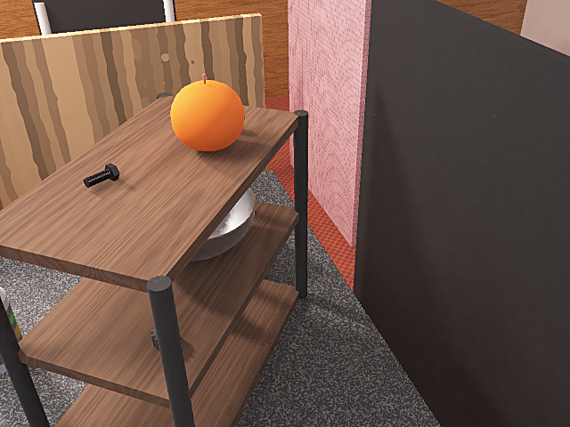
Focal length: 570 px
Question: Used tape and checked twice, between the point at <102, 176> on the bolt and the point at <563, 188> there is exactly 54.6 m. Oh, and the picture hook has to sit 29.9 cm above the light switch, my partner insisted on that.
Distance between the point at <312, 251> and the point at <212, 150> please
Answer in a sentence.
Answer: It comes to 40 cm.

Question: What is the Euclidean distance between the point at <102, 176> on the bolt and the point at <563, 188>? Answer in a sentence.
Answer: That 54.6 m doesn't fit this picture. I'd estimate 54.6 cm.

